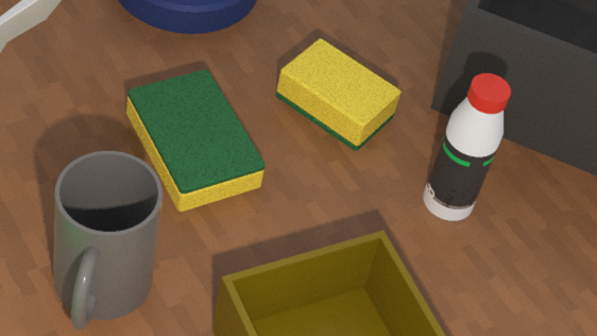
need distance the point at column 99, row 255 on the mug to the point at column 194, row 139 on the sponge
The distance is about 17.7 centimetres.
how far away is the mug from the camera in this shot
81.2 centimetres or so.
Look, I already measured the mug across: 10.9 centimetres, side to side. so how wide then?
10.9 centimetres
